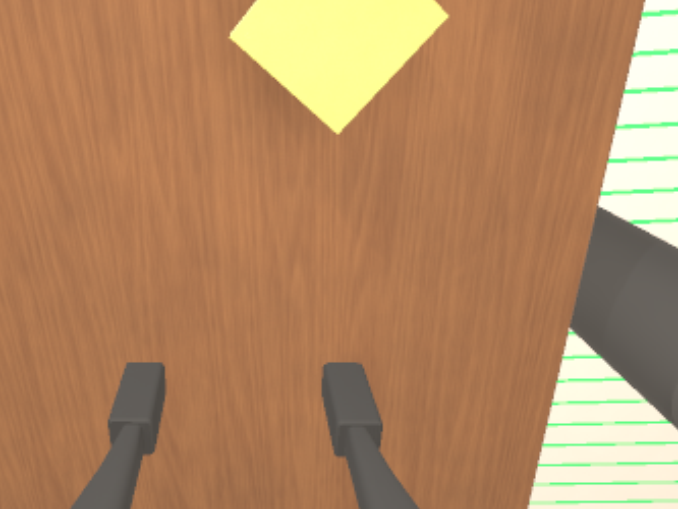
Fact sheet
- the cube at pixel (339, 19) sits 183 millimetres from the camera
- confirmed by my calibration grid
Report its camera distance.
183 millimetres

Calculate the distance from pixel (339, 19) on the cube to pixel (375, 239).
~124 millimetres

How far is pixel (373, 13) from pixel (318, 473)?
~275 millimetres

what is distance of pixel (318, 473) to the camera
~345 millimetres

